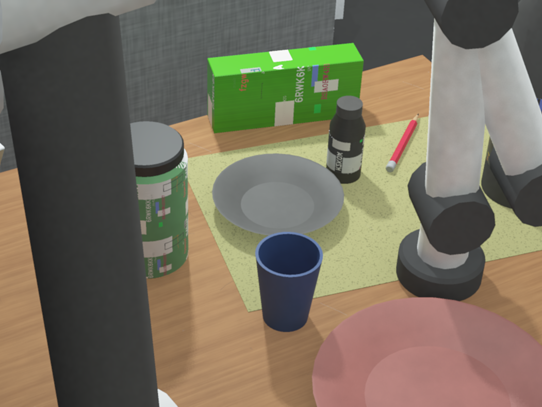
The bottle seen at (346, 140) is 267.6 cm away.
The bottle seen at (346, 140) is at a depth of 267.6 cm.
